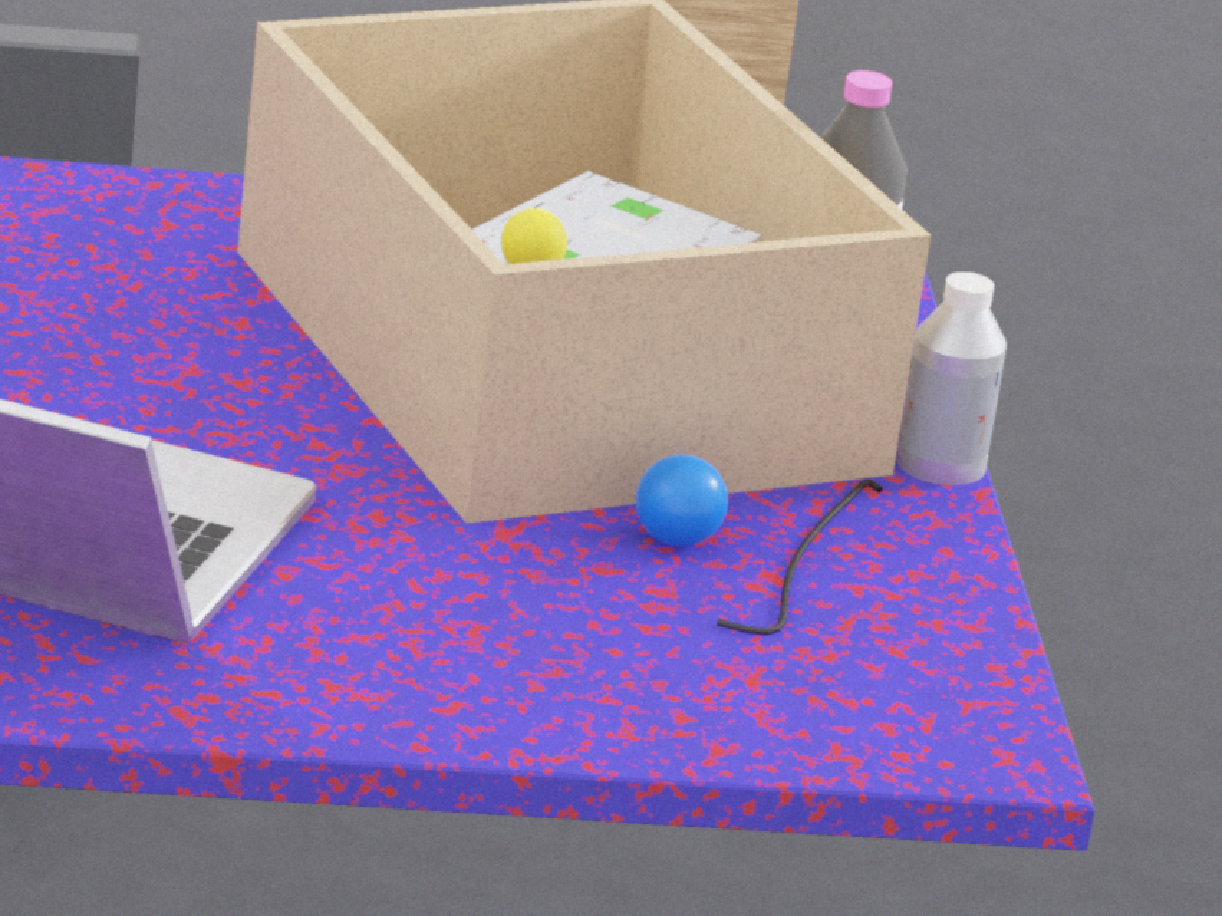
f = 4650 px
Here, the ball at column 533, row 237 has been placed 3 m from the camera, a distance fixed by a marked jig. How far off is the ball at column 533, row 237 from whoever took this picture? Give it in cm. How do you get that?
Distance = 300.0 cm (from the question)
There's nothing to calculate: the depth is 300.0 cm.
